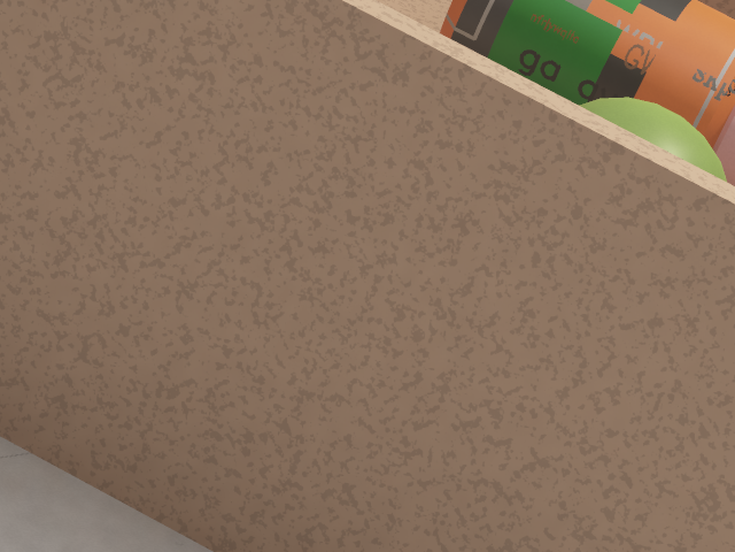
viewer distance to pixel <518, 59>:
1.7 m.
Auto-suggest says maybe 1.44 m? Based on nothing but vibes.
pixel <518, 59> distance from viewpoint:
1.7 m.
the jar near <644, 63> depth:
1.69 m.
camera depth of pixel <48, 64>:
1.28 m.
